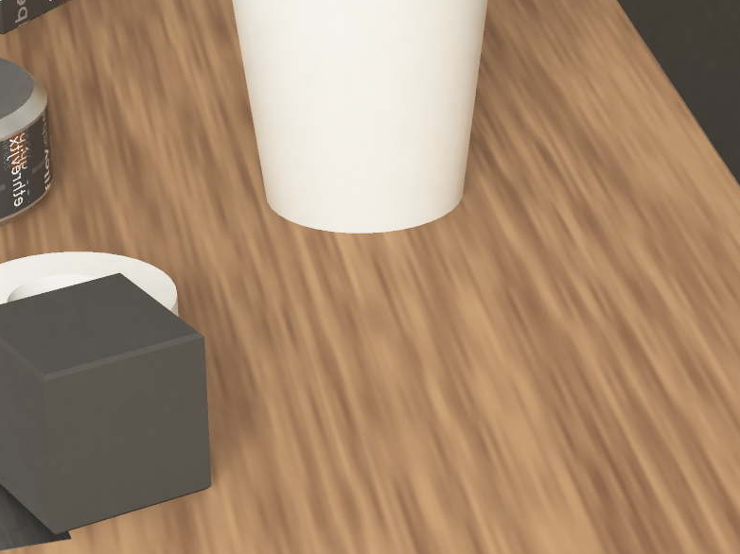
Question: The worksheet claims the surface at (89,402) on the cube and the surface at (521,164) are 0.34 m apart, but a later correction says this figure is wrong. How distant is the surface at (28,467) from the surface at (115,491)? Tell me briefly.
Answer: Somewhere around 0.023 m.

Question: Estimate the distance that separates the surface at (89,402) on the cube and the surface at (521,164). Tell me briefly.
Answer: Around 0.262 m.

